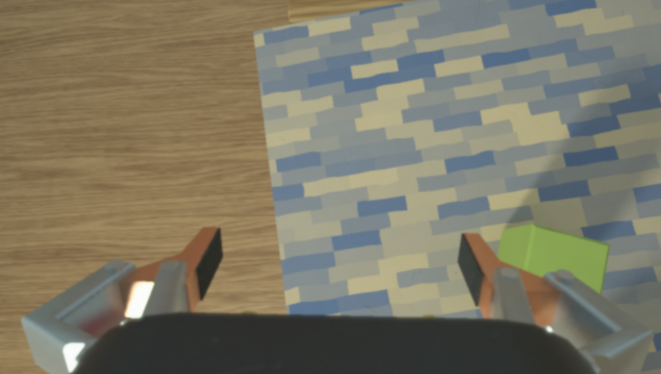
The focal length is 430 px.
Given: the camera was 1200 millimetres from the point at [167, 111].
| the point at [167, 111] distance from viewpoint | 1200 millimetres |
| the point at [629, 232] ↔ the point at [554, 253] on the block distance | 92 millimetres |
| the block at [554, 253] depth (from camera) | 211 millimetres |
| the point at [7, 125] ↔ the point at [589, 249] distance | 1498 millimetres |
